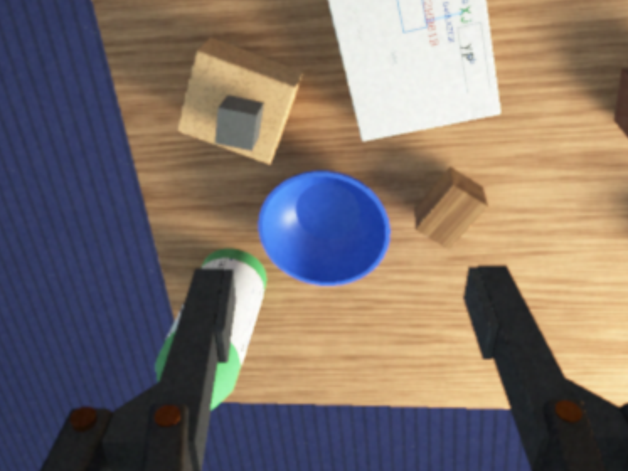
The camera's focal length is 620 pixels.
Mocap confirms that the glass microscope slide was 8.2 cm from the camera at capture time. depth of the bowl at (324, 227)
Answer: 47.1 cm.
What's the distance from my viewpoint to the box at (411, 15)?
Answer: 35.7 cm.
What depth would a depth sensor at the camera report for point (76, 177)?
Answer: 156.7 cm.
